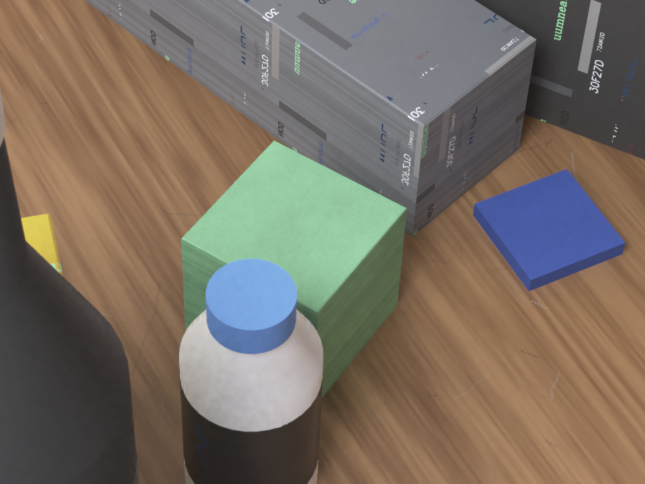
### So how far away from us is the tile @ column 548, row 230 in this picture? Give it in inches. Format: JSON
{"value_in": 30.2}

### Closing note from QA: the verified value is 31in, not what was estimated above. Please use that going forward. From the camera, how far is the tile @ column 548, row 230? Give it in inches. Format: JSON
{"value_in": 31}

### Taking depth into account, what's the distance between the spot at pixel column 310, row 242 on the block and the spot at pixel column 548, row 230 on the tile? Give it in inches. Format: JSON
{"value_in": 5}

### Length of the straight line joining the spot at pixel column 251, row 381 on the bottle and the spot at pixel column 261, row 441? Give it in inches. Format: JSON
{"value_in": 1.1}

